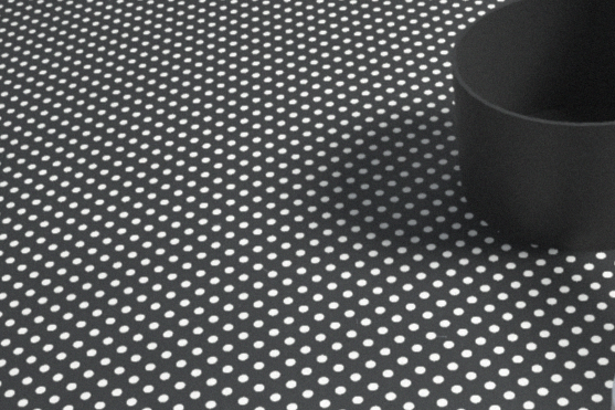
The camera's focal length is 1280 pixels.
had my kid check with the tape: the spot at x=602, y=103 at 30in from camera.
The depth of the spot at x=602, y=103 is 30in.
